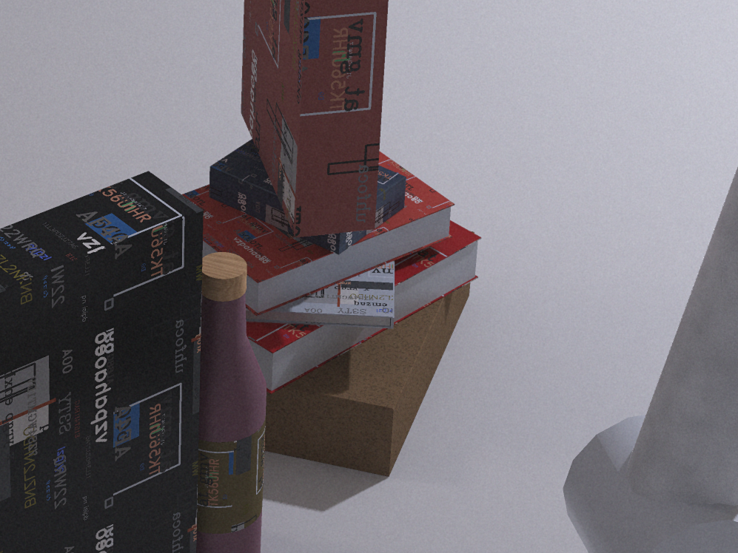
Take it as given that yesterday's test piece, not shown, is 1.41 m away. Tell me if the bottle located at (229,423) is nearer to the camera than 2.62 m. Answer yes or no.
Yes
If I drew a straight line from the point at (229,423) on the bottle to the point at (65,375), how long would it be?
0.15 m
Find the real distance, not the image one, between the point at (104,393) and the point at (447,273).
0.4 m
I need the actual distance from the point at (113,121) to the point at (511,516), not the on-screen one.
0.58 m
